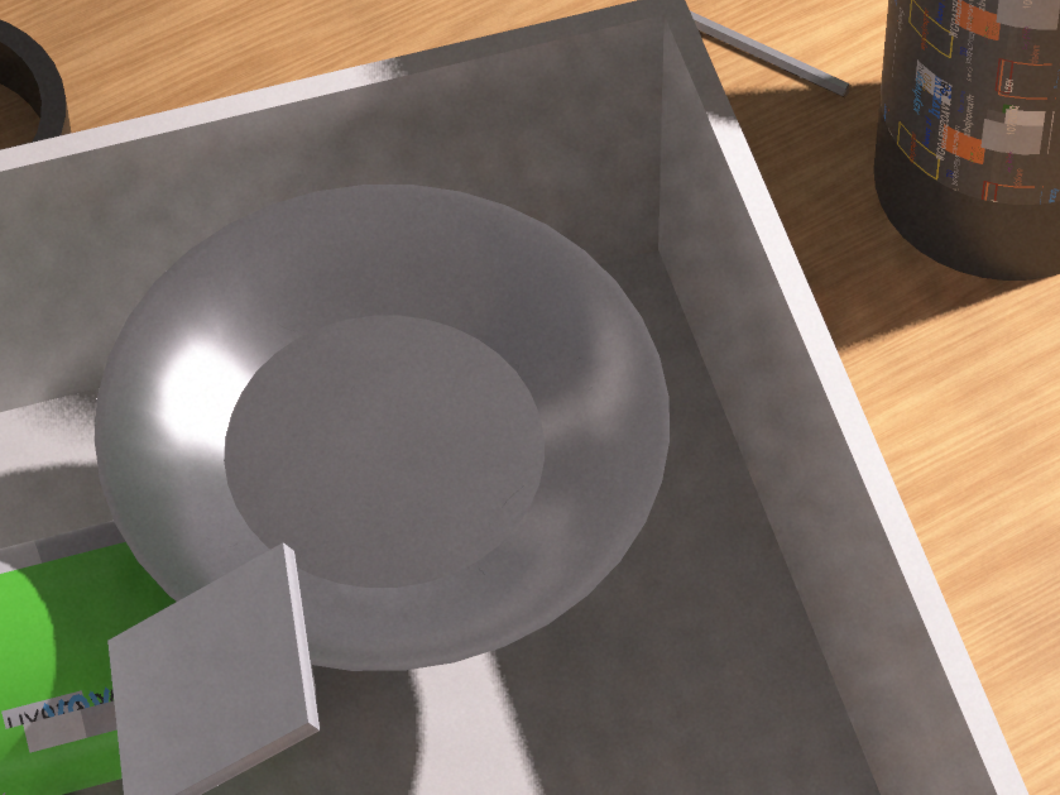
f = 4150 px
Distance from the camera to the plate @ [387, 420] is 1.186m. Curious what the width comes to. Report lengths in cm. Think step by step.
Distance from the camera ≈ 118.6 cm (from the question)
Opposite edges: (136, 307), (633, 539)
Apparent size = √((633 − 136)² + (539 − 307)²) = 548 px
Real size = distance from the camera × apparent size ÷ focal length = 118.6 × 548 ÷ 4150 = 15.7 cm
